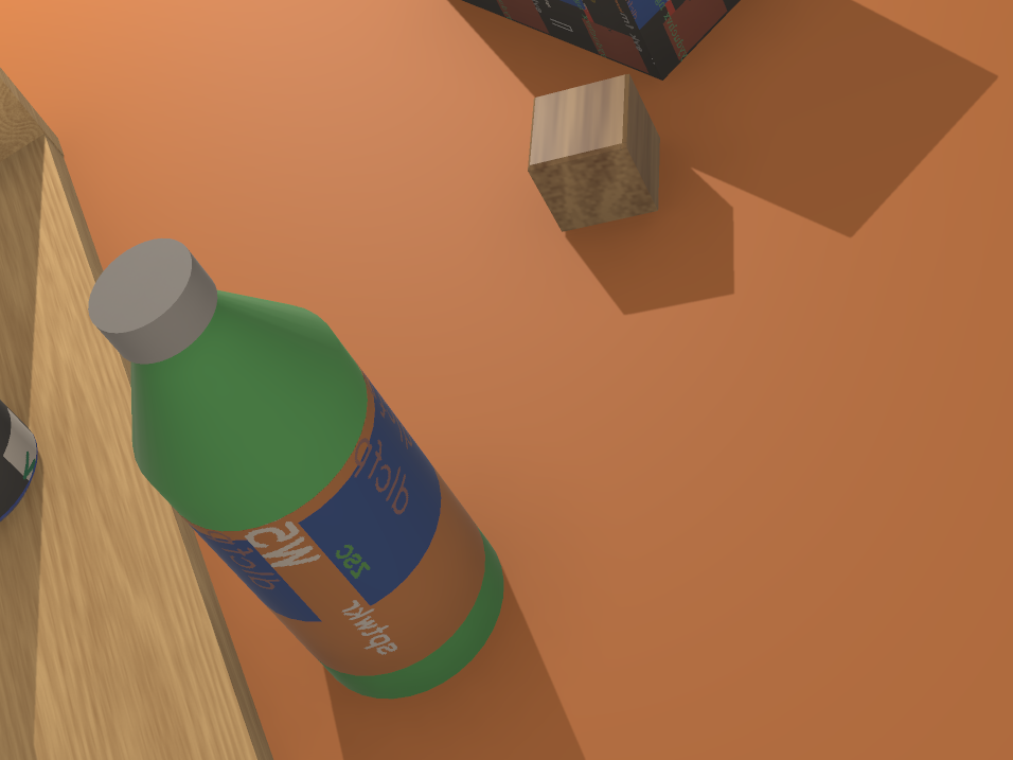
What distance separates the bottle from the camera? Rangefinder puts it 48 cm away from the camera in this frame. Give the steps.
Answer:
Depth = 48.0 cm, as given
There's nothing to calculate: the depth is 48.0 cm.
